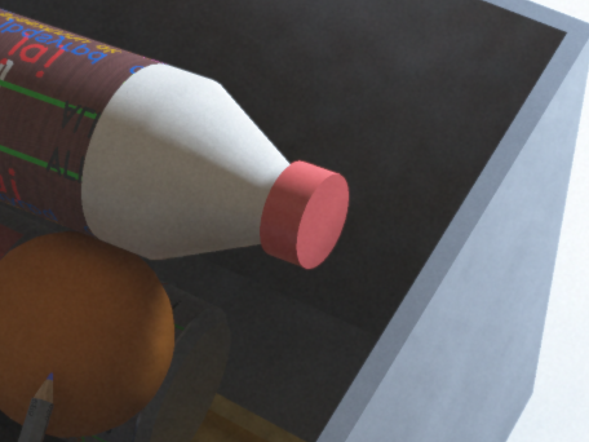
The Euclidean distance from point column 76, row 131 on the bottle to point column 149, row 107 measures 24 mm.
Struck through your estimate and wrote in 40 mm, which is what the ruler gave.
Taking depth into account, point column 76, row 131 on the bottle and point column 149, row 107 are 40 mm apart.
